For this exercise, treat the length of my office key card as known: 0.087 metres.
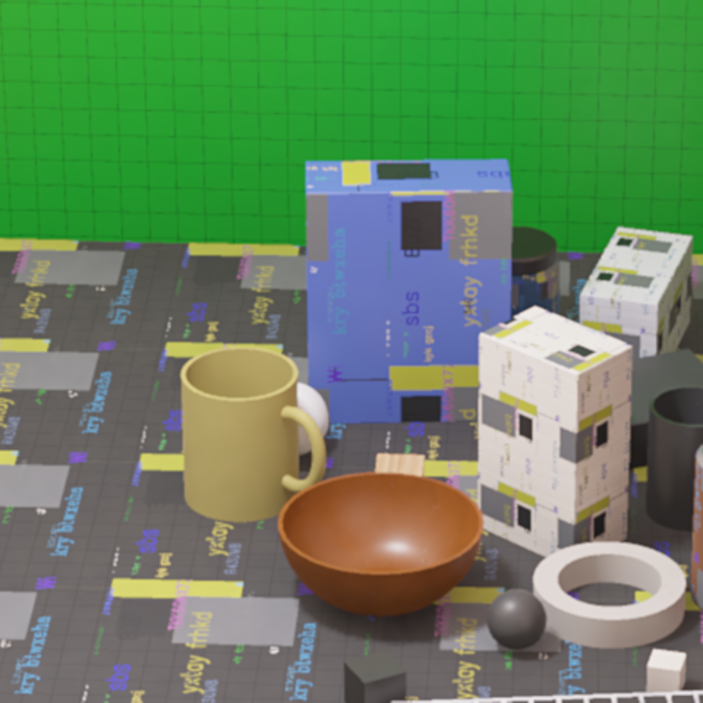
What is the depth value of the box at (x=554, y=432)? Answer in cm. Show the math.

Real span ≈ 17.7 cm
Edge pixels: (549, 555), (557, 317)
Span in the image = √((557 - 549)² + (555 - 317)²) = 238 px
Focal length ≈ 3860 px
Distance from the camera = focal length · real span / span in the image = 3860 · 17.7 / 238 = 287.1 cm
